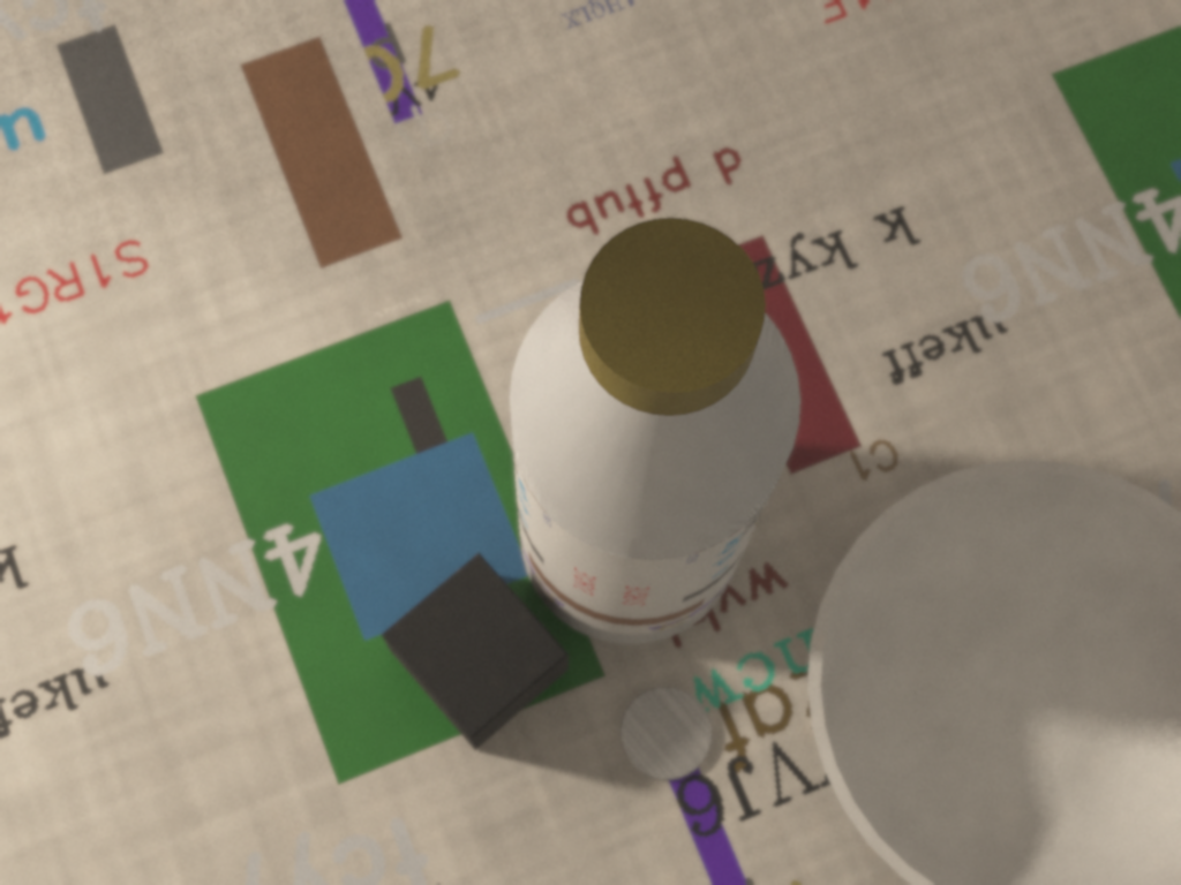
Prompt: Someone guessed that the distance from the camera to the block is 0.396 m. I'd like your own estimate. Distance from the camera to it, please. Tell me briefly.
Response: 0.415 m from the camera.

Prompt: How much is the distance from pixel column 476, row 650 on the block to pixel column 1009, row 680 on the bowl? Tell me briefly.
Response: About 0.132 m apart.

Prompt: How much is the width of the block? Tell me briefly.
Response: Roughly 0.031 m.

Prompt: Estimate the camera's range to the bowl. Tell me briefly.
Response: 0.437 m, roughly.

